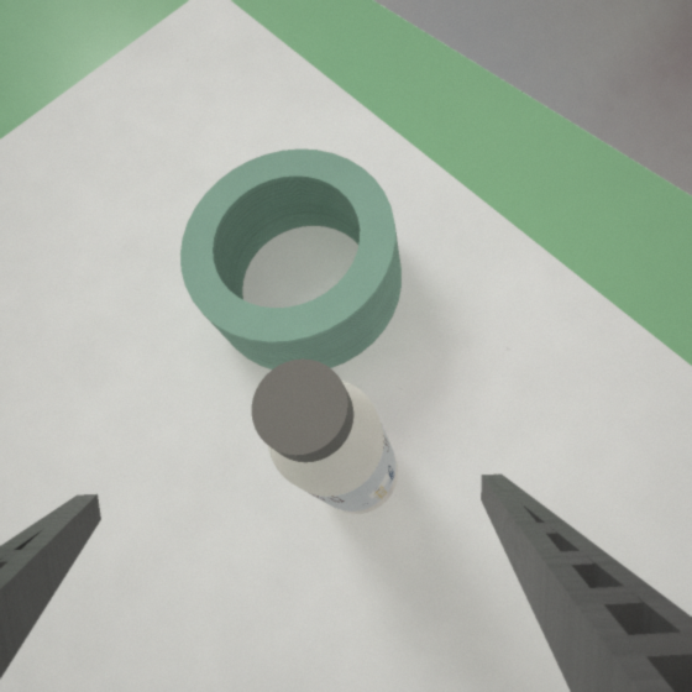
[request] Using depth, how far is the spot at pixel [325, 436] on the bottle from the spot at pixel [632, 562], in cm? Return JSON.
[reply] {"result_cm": 17.4}
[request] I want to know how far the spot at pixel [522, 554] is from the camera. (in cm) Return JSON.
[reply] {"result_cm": 9.7}
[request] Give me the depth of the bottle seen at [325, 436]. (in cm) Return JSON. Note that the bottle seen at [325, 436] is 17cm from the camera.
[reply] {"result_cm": 17}
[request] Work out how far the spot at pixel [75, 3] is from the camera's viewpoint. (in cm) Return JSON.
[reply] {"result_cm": 45.5}
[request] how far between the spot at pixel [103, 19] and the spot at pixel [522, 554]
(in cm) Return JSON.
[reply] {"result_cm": 49.7}
